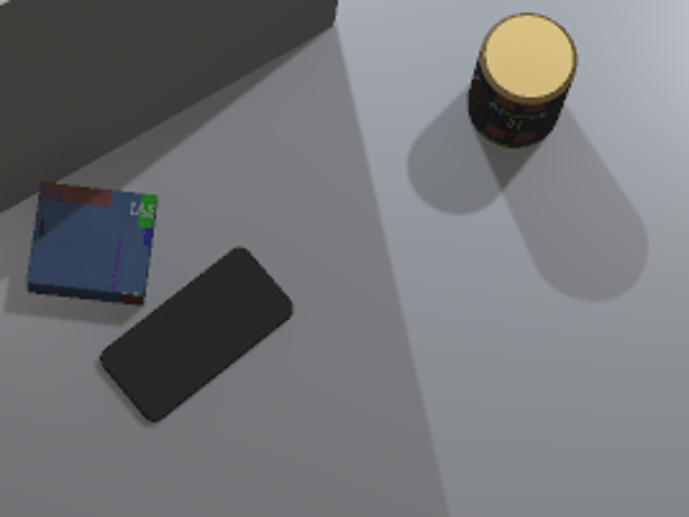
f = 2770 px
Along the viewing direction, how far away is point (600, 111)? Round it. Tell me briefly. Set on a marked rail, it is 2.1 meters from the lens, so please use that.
That's given as 2.1 meters.
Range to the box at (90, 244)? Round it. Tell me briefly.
Depth: 2 meters.
